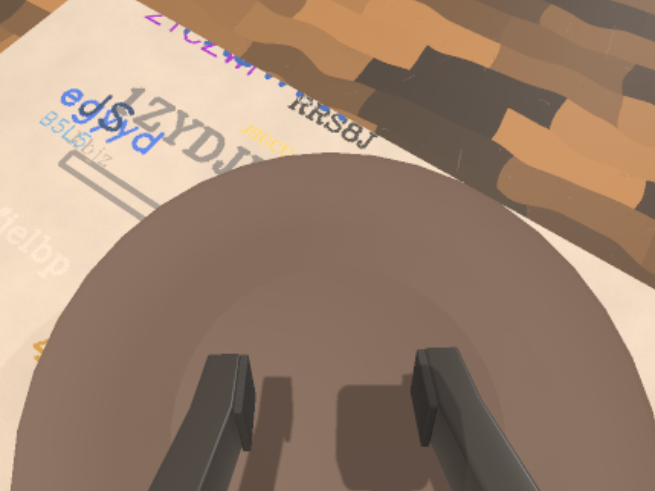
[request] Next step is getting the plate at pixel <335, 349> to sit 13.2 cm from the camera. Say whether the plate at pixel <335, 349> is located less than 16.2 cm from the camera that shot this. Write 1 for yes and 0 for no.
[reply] 0
